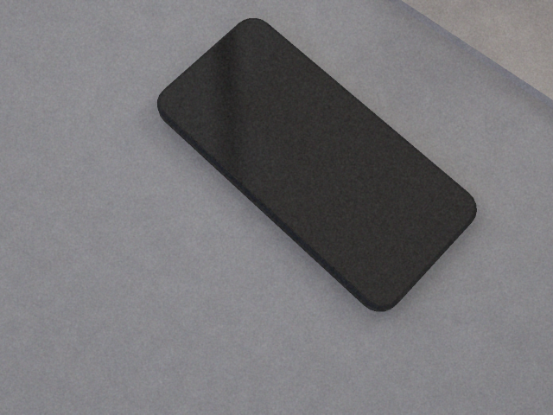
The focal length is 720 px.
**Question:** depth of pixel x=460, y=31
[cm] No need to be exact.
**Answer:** 38 centimetres

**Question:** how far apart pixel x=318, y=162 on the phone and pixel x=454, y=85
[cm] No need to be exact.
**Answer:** 9 centimetres

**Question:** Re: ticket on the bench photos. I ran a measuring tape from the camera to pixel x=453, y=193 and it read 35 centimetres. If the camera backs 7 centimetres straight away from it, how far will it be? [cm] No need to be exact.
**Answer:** 42 centimetres

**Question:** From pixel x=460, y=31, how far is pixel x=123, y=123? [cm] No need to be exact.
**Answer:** 18 centimetres

